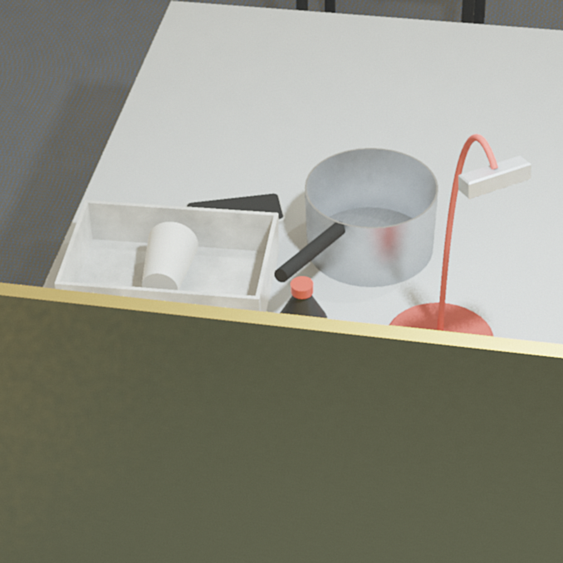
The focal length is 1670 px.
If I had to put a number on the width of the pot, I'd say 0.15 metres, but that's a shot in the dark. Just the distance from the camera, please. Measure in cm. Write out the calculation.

Physical size ≈ 19.3 cm
Edges: (305, 214), (435, 220)
Size in pixels = √((435 − 305)² + (220 − 214)²) = 130 px
Depth = focal length × physical size / size in pixels = 1670 × 19.3 / 130 = 247.9 cm
